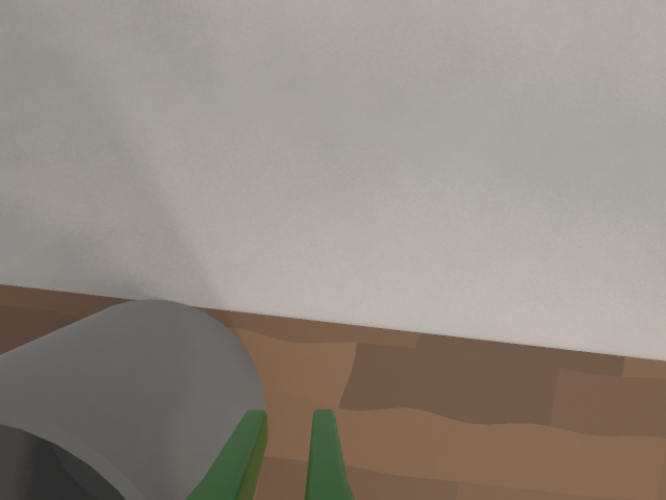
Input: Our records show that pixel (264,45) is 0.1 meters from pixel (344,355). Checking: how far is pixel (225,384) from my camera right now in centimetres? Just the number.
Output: 12.2
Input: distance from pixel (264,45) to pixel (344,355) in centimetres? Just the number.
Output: 10
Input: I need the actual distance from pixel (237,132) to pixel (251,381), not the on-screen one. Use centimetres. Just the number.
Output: 7.6
